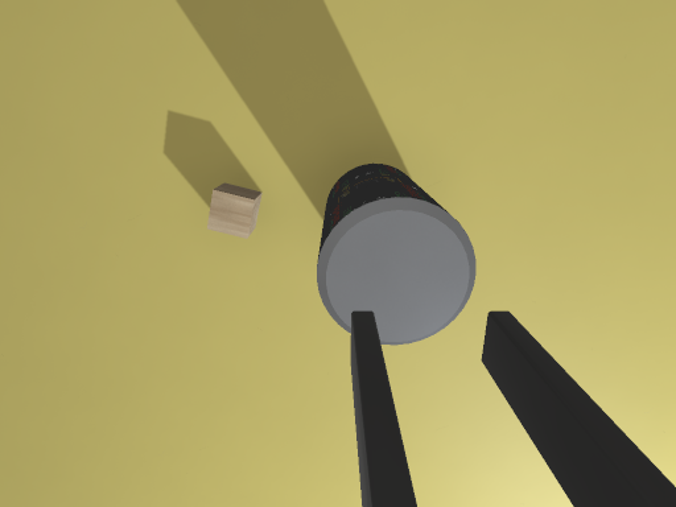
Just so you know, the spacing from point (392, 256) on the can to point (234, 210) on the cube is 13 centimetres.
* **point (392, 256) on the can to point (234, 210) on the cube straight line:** 13 centimetres
